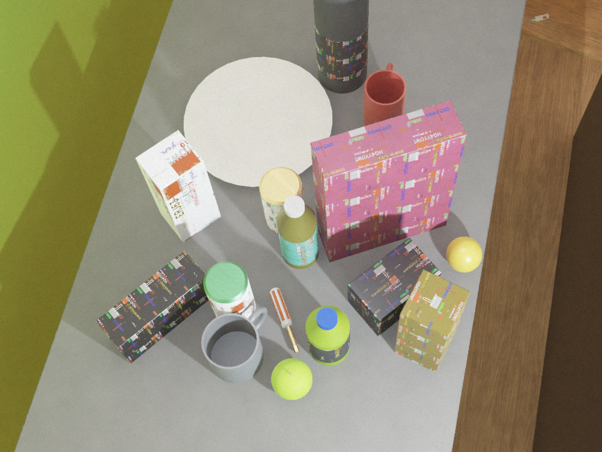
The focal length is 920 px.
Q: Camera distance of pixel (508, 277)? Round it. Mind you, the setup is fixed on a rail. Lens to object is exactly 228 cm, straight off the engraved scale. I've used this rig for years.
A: 228 cm.
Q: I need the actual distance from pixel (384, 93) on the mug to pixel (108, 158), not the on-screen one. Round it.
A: 68 cm.
